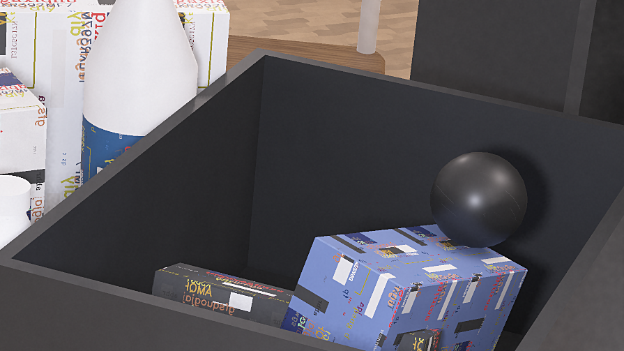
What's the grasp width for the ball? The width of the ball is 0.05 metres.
0.05 metres
